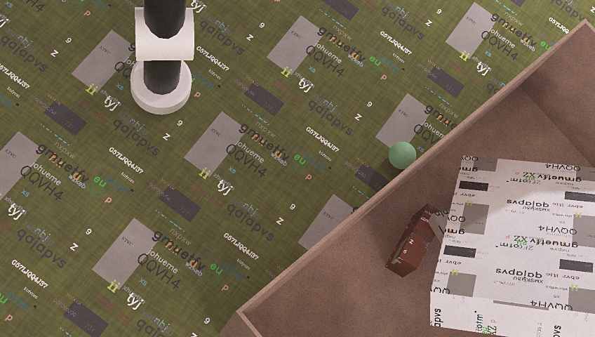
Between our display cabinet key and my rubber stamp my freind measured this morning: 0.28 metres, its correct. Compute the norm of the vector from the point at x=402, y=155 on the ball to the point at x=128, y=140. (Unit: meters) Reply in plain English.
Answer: approx 0.386 metres
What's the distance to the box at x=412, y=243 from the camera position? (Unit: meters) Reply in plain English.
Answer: 1.194 metres from the camera.
